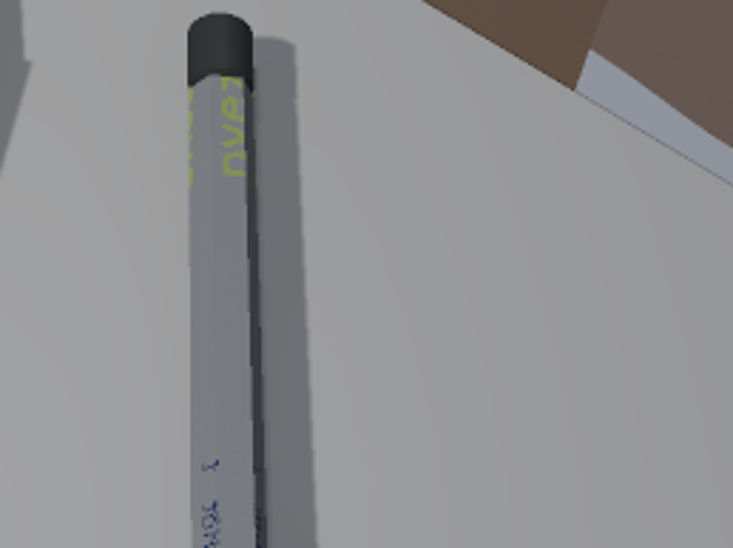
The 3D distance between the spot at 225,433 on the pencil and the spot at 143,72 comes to 5.7 centimetres.
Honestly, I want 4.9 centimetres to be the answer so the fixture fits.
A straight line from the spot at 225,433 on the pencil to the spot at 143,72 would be 5.7 centimetres long.
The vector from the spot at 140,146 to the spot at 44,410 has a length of 4 centimetres.
